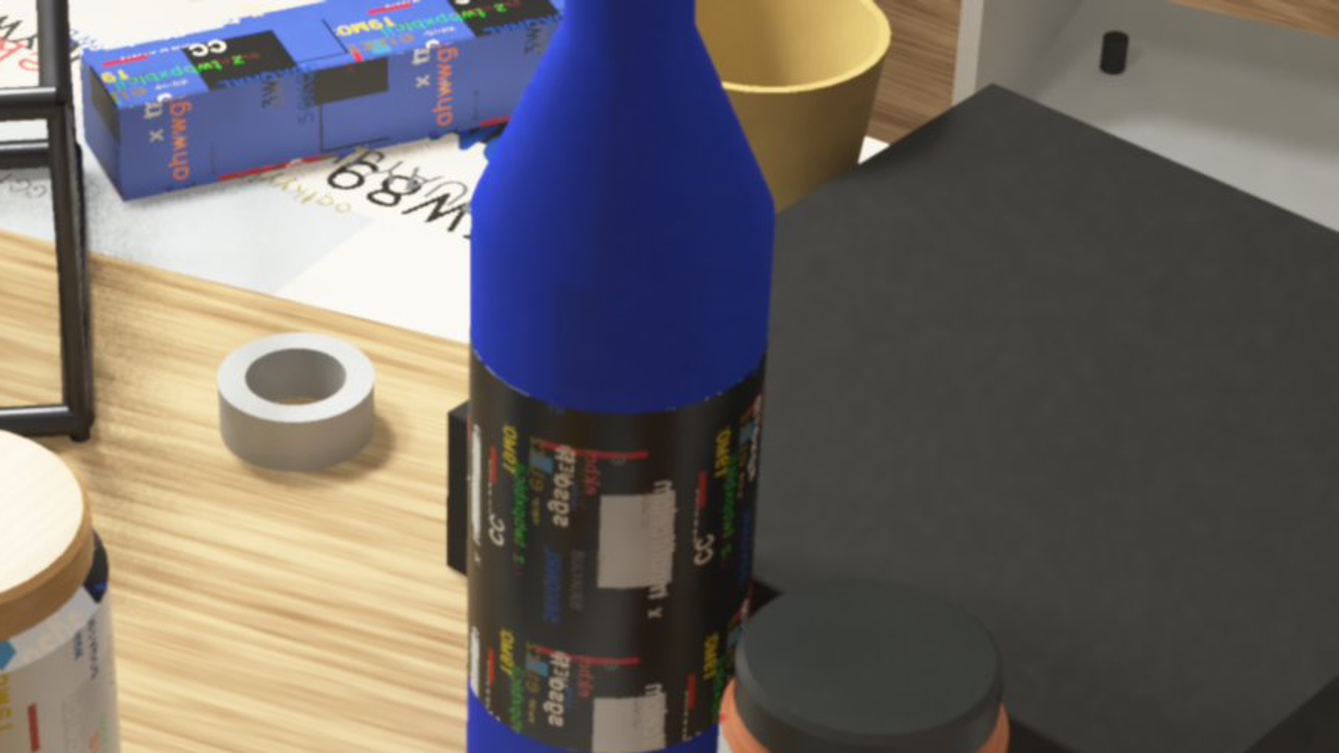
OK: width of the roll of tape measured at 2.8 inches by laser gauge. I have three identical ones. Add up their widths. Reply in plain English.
It works out to 8.4 inches.
